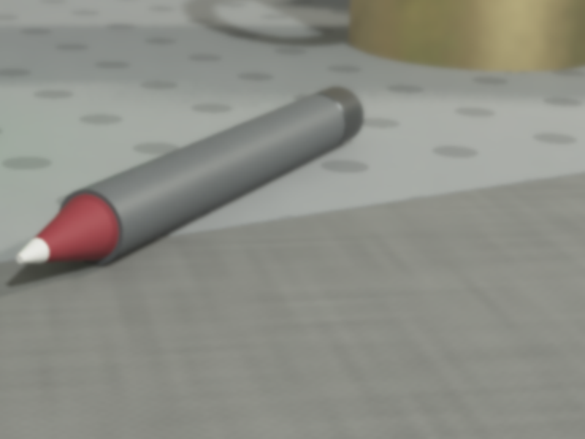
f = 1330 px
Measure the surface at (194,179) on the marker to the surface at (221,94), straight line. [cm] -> roughly 11 centimeters
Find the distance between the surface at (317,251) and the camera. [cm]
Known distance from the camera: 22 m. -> About 22 centimeters, going by the photo. Is 22 m a typo?
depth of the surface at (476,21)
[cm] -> roughly 37 centimeters
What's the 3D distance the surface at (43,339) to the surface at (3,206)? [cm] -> roughly 6 centimeters
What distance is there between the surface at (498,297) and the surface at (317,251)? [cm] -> roughly 3 centimeters
